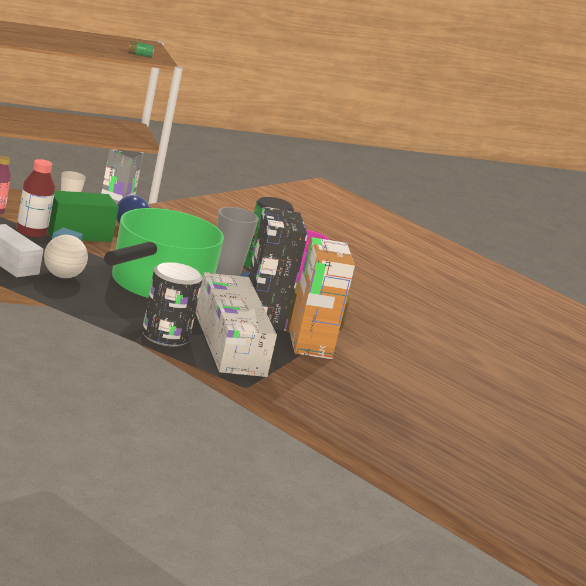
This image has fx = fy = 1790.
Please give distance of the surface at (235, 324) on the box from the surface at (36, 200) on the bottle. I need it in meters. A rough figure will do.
0.5
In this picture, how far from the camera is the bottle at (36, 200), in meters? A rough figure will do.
3
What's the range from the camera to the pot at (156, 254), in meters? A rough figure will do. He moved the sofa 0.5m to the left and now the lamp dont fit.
2.8
